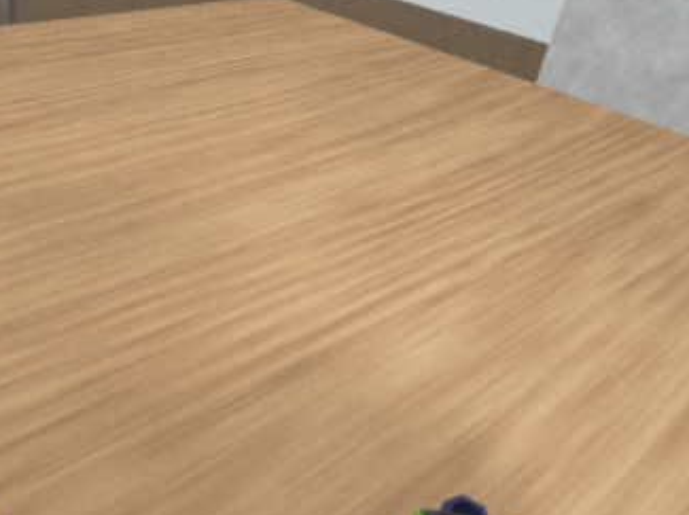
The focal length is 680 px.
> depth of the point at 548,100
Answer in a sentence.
Relative to the camera, the point at 548,100 sits at a depth of 457 millimeters.
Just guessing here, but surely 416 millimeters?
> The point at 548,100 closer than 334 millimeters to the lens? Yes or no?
No.
